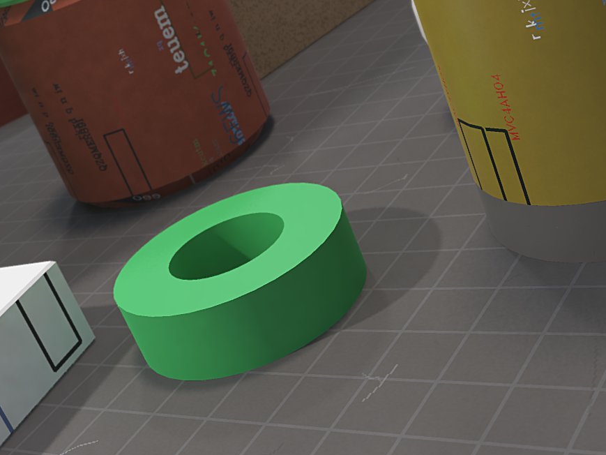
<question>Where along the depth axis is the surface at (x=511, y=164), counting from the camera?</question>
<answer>24.2 cm</answer>
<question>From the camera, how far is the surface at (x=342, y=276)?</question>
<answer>26.3 cm</answer>
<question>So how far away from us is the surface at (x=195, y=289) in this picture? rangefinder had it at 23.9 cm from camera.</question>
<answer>23.9 cm</answer>
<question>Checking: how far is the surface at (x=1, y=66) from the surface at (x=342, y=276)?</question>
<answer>33.2 cm</answer>
